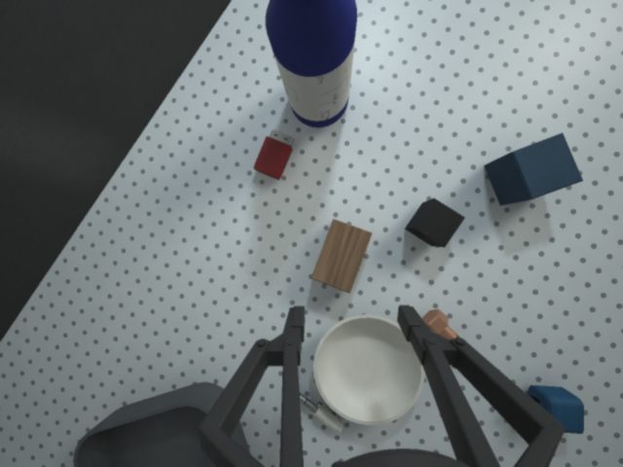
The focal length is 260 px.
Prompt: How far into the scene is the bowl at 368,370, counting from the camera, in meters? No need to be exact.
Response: 0.24 meters

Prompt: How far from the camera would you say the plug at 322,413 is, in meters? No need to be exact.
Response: 0.24 meters

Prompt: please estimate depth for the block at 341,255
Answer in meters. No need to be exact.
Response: 0.23 meters

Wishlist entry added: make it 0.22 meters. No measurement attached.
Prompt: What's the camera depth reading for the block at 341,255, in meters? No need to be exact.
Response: 0.23 meters

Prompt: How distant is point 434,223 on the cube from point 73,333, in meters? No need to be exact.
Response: 0.37 meters

